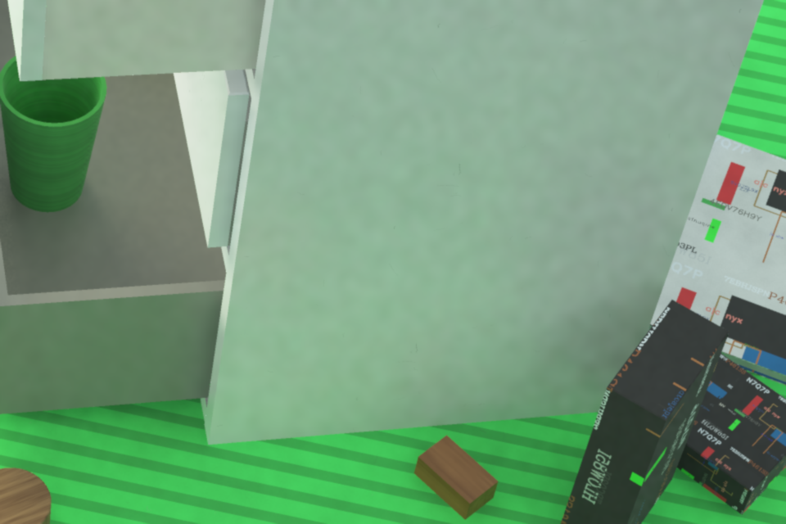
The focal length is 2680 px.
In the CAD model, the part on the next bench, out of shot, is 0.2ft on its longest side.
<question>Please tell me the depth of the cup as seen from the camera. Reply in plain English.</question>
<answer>The distance from the camera to the cup is 5.7ft.</answer>
